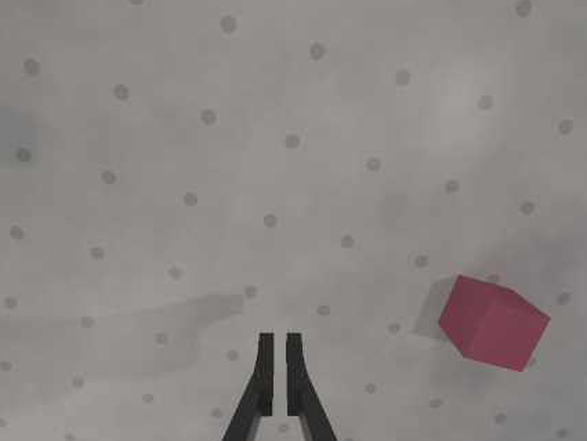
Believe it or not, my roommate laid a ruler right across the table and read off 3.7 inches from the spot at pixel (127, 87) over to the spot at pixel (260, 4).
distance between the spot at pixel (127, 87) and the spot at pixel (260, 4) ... 3.7 inches
